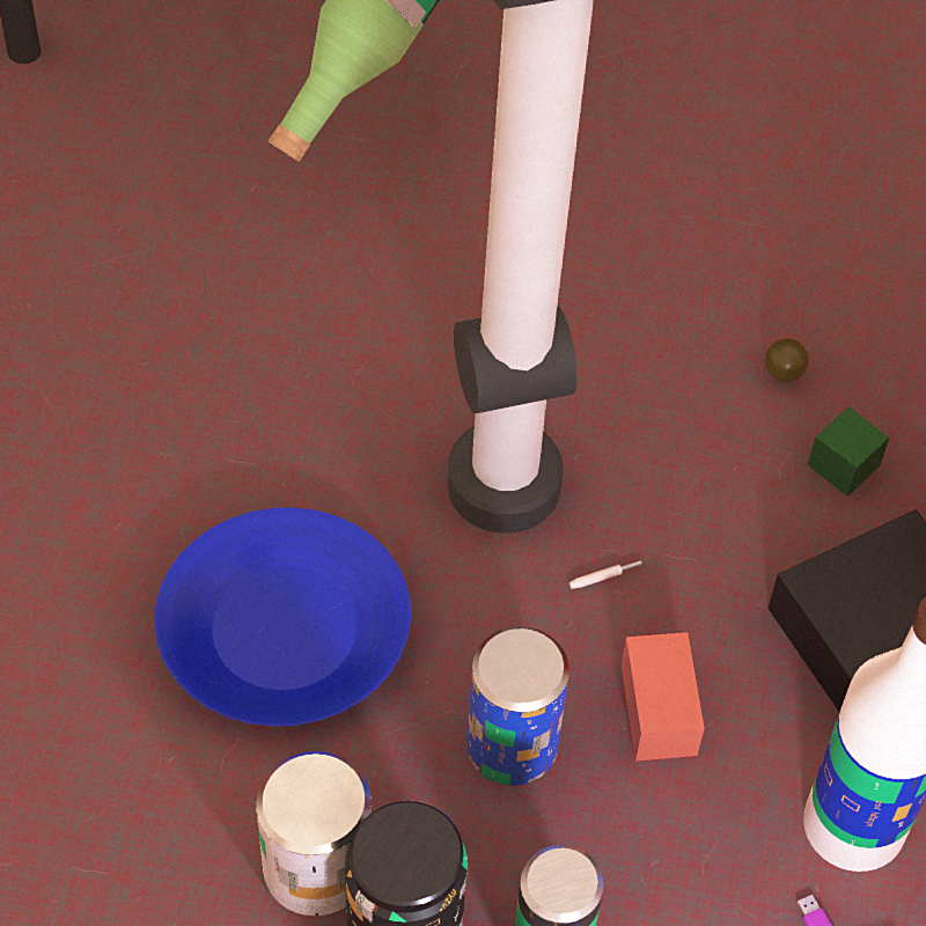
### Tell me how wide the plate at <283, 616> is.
Around 18 centimetres

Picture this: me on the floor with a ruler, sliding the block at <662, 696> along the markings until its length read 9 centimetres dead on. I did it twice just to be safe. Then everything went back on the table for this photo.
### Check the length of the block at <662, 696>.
9 centimetres

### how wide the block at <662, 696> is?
Around 5 centimetres

